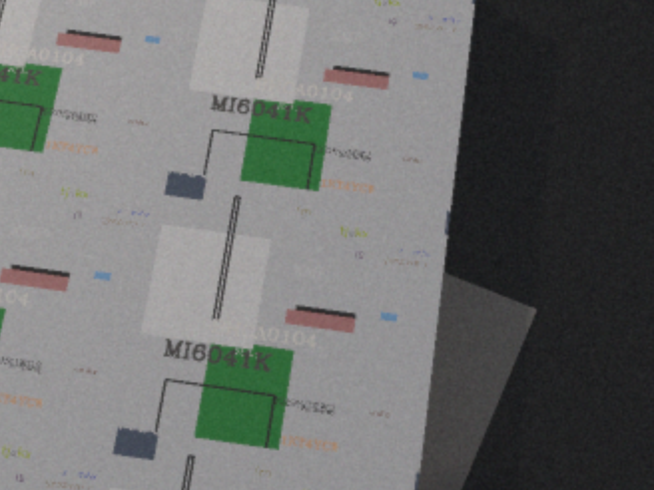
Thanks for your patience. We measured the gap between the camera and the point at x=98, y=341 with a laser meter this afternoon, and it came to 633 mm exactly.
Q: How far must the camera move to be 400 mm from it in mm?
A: 233 mm
